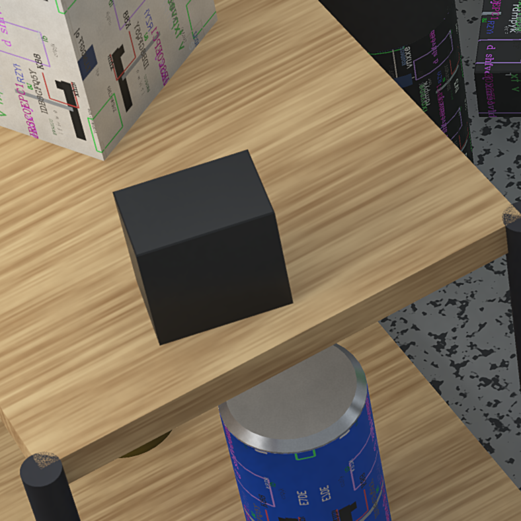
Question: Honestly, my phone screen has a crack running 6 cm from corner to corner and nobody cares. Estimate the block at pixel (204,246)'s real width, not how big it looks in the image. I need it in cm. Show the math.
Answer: Depth ≈ 96.9 cm
Edge pixels: (133, 269), (277, 224)
Size in the image = √((277 − 133)² + (269 − 224)²) = 151 px
Focal length ≈ 2510 px
Actual size = depth × size in the image ÷ focal length = 96.9 × 151 ÷ 2510 = 5.8 cm
